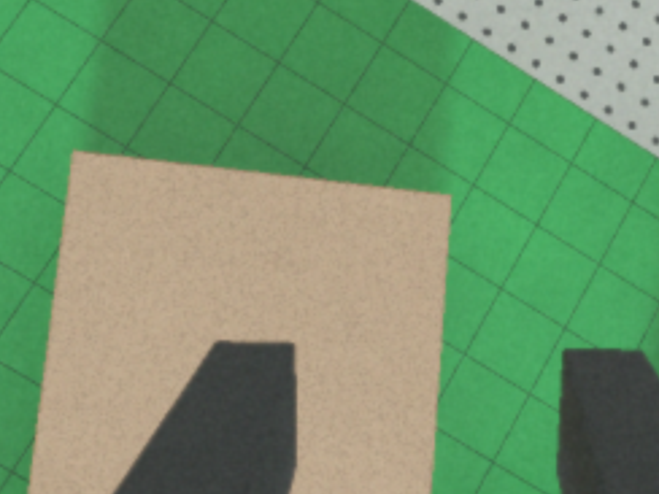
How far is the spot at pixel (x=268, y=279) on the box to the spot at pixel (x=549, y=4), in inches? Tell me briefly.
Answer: roughly 43 in
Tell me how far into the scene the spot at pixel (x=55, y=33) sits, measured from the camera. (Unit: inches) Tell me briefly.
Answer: Approximately 18 in.
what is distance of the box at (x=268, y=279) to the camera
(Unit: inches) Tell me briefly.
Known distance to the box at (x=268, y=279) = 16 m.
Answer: That 16 m doesn't fit this picture. I'd estimate 16 in.
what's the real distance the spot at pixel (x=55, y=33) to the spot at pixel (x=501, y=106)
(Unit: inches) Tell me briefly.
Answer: It comes to 7 in.
